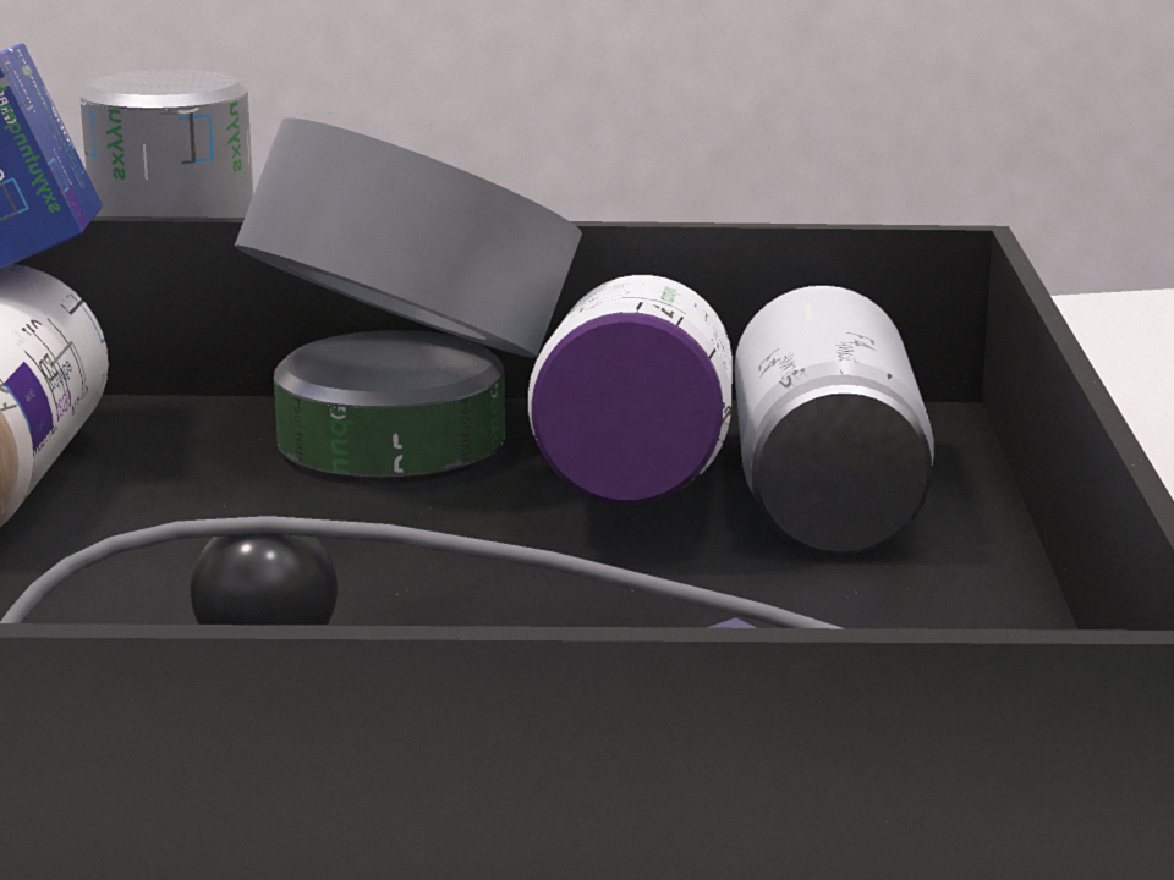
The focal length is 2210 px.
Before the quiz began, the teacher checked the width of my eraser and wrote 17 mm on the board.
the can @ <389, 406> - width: 83 mm.
